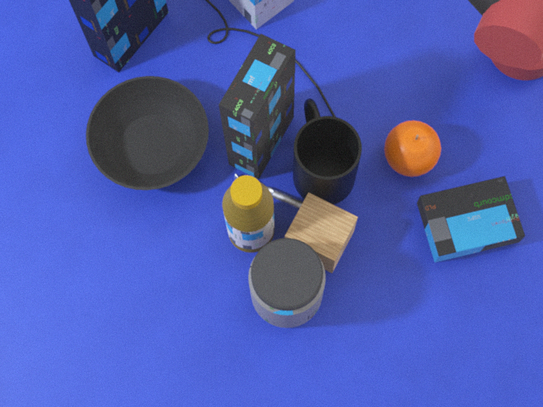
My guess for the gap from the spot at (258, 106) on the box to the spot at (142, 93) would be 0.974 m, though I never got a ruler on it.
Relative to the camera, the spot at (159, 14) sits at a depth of 1.039 m.
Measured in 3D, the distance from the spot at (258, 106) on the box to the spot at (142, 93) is 0.212 m.
